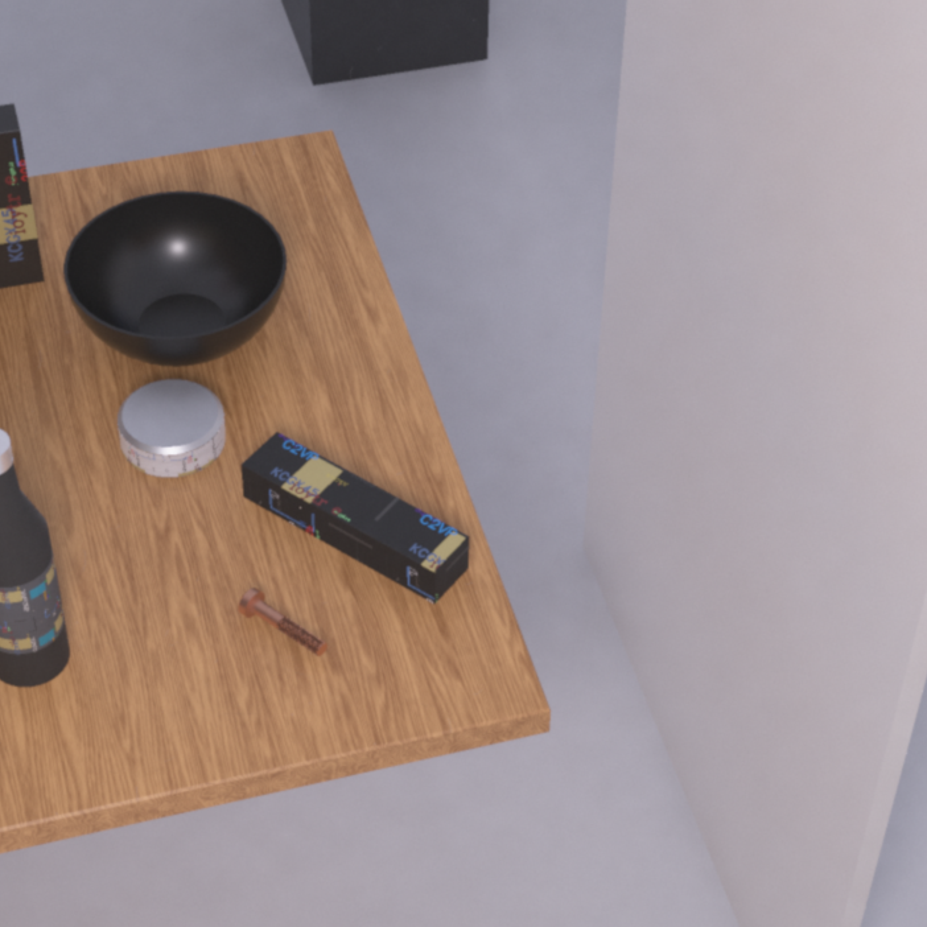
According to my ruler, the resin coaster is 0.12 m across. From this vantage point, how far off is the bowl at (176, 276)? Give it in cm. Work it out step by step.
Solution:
Physical size: about 18.3 cm
Edges: (65, 279), (284, 279)
Apparent size = 284 - 65 = 219 px
Focal length: about 2280 px
Depth = focal length * physical size / apparent size = 2280 * 18.3 / 219 = 190.5 cm
